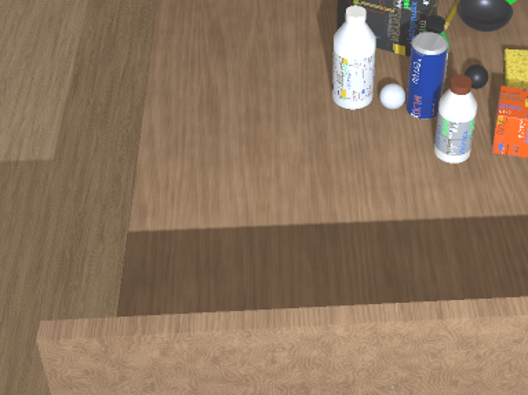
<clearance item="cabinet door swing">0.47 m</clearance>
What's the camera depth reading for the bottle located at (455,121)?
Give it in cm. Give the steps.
True size ≈ 5.2 cm
Edges: (437, 116), (474, 121)
Size in the image = √((474 - 437)² + (121 - 116)²) = 37 px
Focal length ≈ 980 px
Distance = focal length · true size / size in the image = 980 · 5.2 / 37 = 137.7 cm
